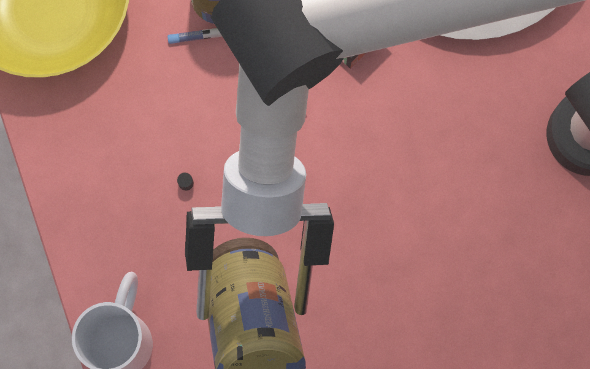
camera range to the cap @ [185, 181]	124.6 centimetres
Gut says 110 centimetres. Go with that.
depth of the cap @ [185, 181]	124.6 centimetres
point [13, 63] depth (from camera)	126.3 centimetres
